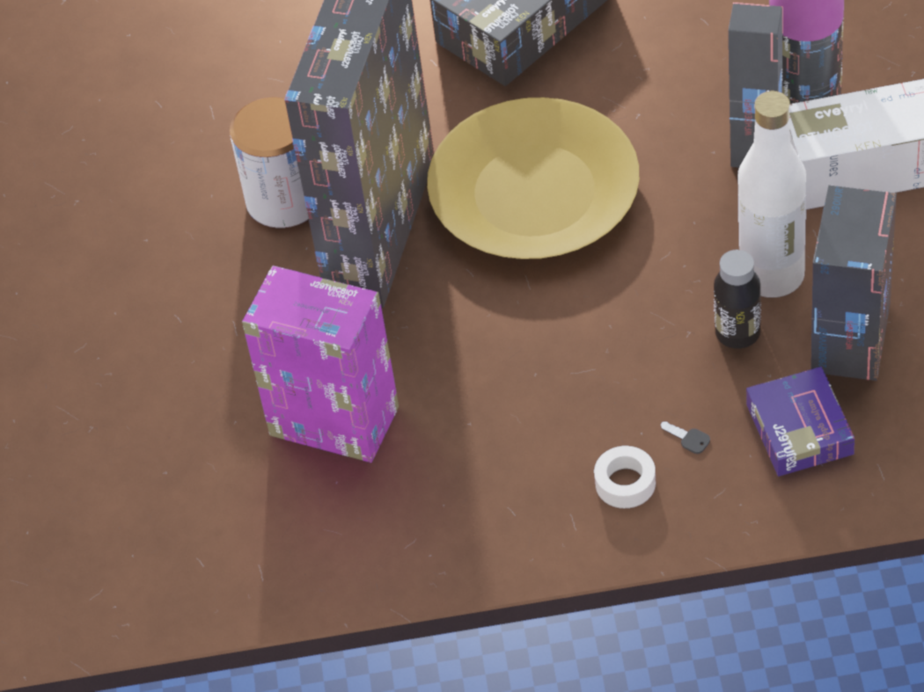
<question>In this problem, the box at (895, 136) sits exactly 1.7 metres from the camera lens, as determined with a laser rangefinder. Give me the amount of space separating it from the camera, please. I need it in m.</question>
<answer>1.7</answer>
